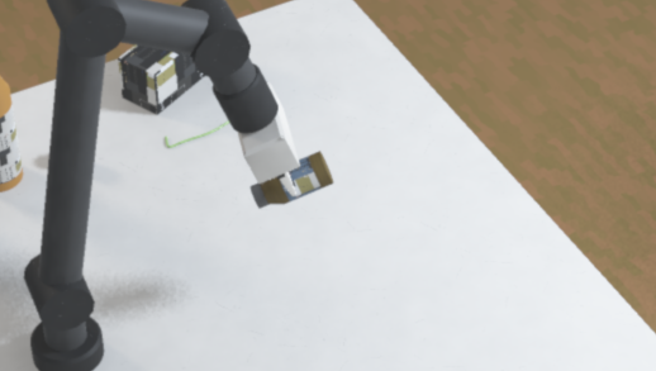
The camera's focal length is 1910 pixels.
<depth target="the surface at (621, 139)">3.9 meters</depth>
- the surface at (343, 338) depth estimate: 2.36 meters.
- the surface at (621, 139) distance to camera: 3.9 meters.
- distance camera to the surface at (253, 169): 2.2 meters.
